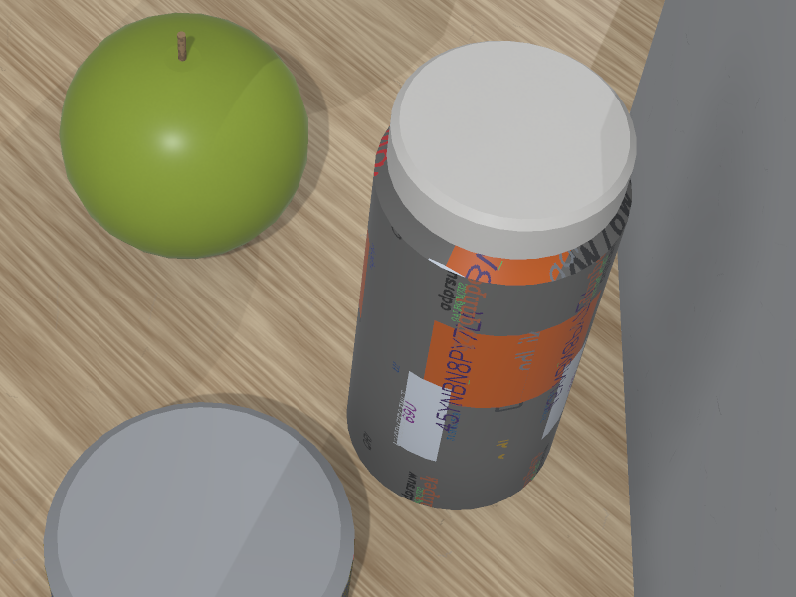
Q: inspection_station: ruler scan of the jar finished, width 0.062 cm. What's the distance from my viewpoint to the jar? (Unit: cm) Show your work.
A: 0.062 cm can't be right, so I'll go by the picture.
Actual span ≈ 6.2 cm
Edge pixels: (366, 237), (595, 313)
Apparent span = √((595 − 366)² + (313 − 237)²) = 241 px
Focal length ≈ 1580 px
Depth = focal length × actual span ÷ apparent span = 1580 × 6.2 ÷ 241 = 40.6 cm
